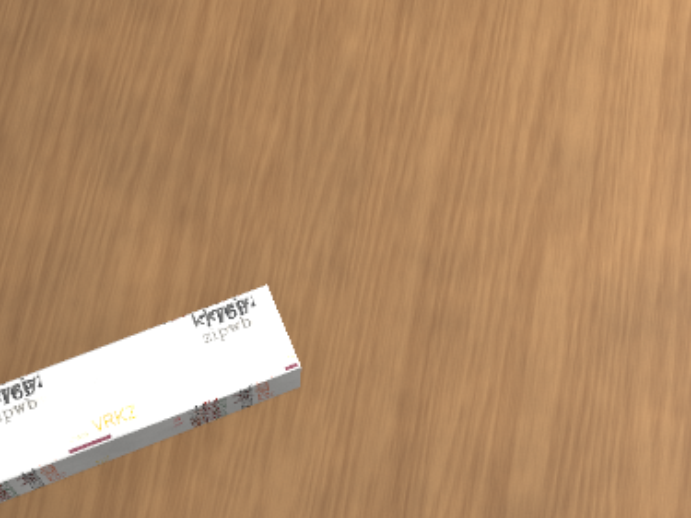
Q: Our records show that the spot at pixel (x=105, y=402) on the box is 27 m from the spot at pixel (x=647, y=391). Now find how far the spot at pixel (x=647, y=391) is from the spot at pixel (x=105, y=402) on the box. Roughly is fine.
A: That 27 m doesn't fit this picture. I'd estimate 27 centimeters.
